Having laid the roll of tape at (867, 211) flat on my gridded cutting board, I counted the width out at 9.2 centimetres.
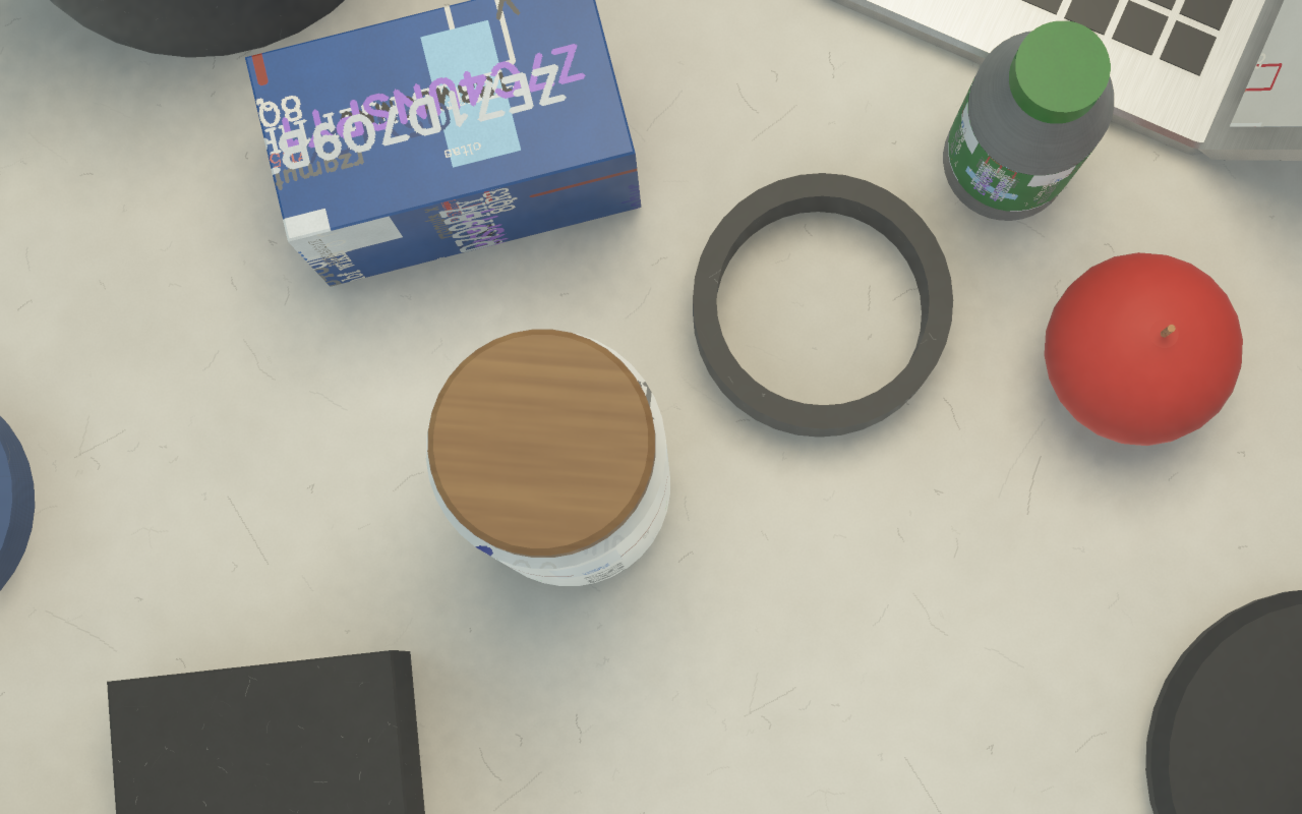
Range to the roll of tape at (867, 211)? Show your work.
Physical size ≈ 9.2 cm (given)
Edge pixels: (693, 305), (952, 305)
Apparent size = 952 − 693 = 259 px
Focal length ≈ 1930 px
Distance from the camera = focal length × physical size ÷ apparent size = 1930 × 9.2 ÷ 259 = 68.6 cm
